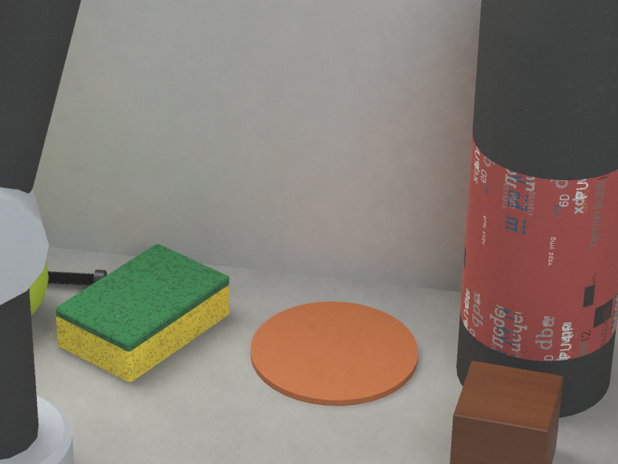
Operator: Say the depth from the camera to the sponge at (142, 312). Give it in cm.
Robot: 116.5 cm from the camera.
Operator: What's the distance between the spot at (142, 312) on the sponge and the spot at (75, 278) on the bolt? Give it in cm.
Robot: They're about 8.1 cm apart.
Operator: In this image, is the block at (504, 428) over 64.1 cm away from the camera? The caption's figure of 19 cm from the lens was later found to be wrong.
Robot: Yes.
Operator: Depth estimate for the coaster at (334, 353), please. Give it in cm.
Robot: Roughly 117.6 cm.
